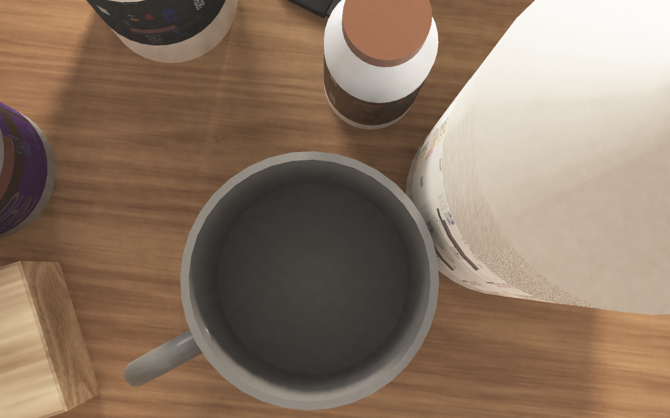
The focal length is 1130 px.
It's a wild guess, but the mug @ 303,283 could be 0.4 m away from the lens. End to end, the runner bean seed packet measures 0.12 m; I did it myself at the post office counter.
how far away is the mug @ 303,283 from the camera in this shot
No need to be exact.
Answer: Roughly 0.5 m.
